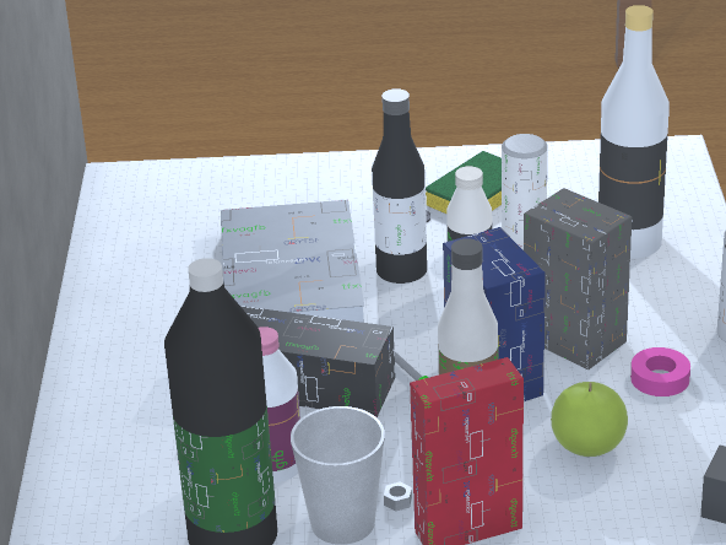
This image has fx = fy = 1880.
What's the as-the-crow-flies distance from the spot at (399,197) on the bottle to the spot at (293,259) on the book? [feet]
0.5 feet
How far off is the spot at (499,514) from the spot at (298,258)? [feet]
1.6 feet
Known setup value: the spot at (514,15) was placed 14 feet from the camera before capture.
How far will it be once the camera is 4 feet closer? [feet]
10 feet
